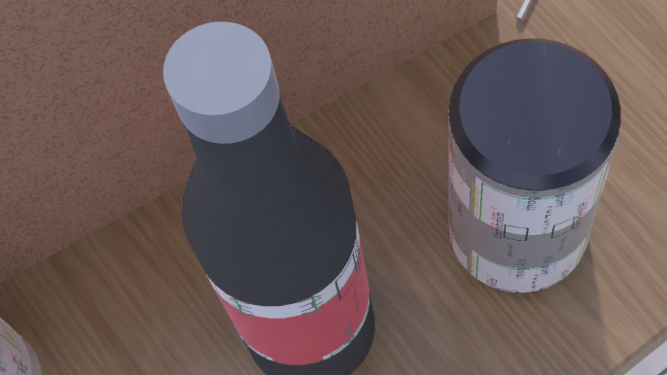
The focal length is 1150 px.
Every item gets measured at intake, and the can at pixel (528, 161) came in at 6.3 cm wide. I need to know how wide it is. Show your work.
Real size: about 6.3 cm (given)
So the width is 6.3 cm.
